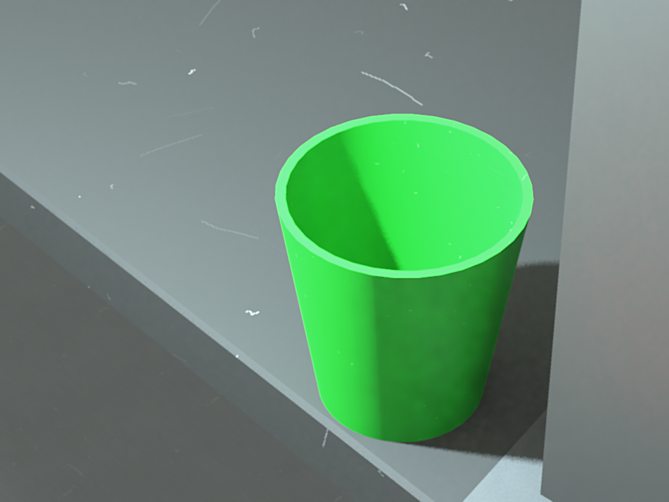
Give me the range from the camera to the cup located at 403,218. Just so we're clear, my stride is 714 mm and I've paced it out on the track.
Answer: 682 mm
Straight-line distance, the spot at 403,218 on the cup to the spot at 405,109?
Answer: 131 mm
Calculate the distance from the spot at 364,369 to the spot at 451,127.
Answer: 85 mm
